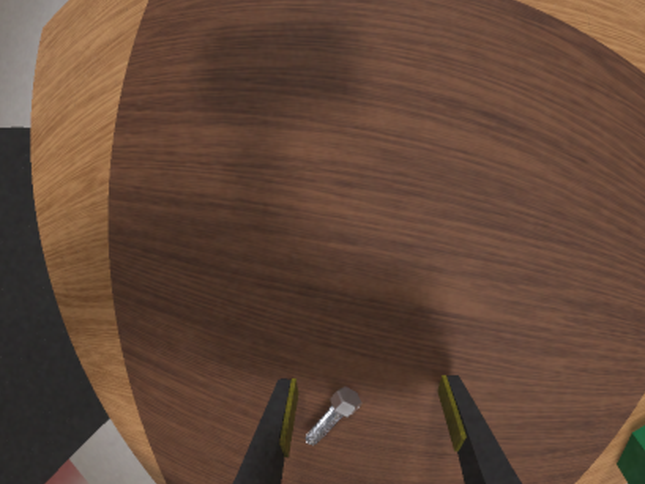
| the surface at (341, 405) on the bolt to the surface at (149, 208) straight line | 5.4 inches |
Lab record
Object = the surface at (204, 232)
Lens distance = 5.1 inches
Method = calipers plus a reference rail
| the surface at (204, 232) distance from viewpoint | 5.1 inches |
